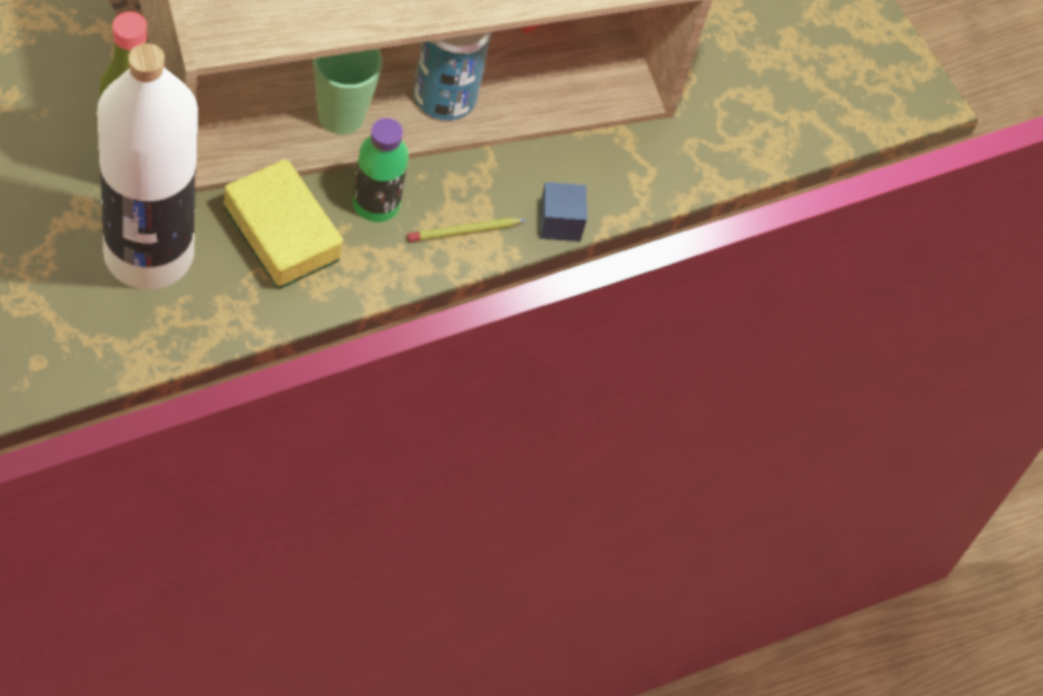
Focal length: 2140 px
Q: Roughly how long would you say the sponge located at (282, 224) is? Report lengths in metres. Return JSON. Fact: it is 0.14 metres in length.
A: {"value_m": 0.14}
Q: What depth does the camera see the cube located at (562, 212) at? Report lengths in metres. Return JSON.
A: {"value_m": 2.51}
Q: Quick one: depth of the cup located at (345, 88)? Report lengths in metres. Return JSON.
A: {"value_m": 2.51}
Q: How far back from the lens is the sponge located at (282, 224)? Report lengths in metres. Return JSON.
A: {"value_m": 2.49}
